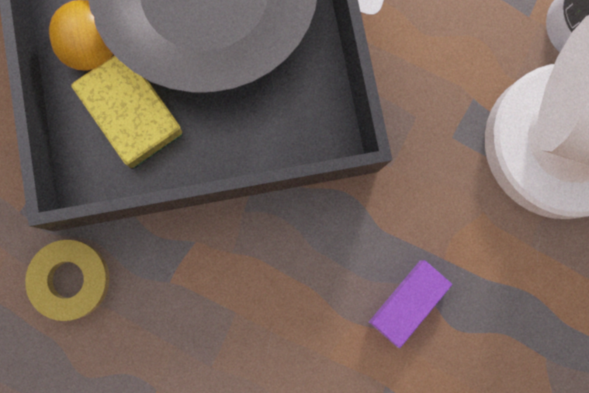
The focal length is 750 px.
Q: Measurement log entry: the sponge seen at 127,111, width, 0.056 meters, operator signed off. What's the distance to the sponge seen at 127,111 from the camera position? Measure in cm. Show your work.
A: True size = 5.6 cm (your figure)
Opposite edges: (101, 127), (154, 91)
Size in the image = sqrt((154 - 101)^2 + (127 - 91)^2) = 64 px
Depth = focal length * true size / size in the image = 750 * 5.6 / 64 = 65.6 cm
